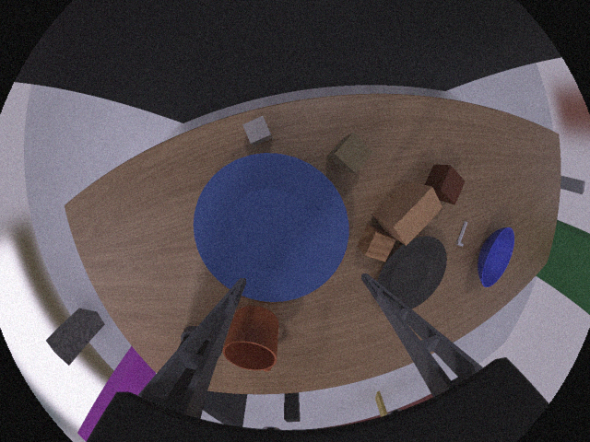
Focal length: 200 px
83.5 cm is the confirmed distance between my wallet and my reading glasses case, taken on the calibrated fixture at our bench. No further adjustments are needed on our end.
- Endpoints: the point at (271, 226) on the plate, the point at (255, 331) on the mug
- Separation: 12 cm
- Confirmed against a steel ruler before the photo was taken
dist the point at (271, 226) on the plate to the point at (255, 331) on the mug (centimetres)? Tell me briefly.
I get 12 cm.
